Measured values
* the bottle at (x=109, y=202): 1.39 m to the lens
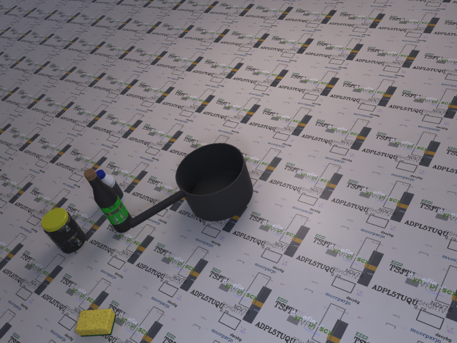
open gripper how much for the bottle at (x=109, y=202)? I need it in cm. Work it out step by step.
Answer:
Depth = 139.0 cm (from the question)
Edges: (98, 206), (116, 194)
Size in pixels = sqrt((116 - 98)^2 + (206 - 194)^2) = 22 px
Focal length ≈ 500 px
True size = depth * size in pixels / focal length = 139.0 * 22 / 500 = 6.1 cm
